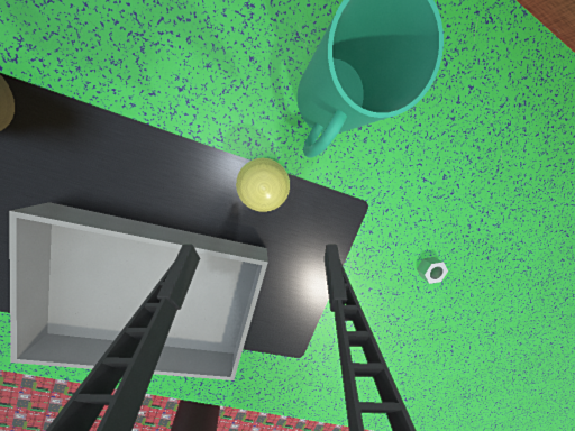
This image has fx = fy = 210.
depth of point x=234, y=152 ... 24 centimeters
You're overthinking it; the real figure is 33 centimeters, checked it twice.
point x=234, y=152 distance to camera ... 33 centimeters
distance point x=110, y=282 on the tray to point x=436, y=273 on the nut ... 60.8 centimeters
